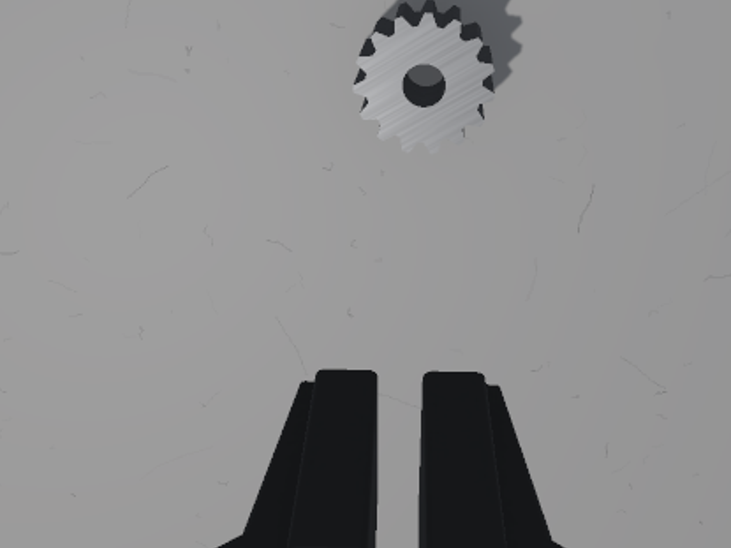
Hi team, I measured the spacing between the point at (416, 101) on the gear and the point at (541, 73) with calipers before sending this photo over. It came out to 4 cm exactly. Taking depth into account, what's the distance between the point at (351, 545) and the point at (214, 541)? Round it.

I get 28 cm.

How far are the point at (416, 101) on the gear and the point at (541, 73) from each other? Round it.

According to the information above, 4 cm.

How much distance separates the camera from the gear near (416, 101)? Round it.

The camera is 25 cm from the gear near (416, 101).

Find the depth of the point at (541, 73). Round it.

The depth is 27 cm.

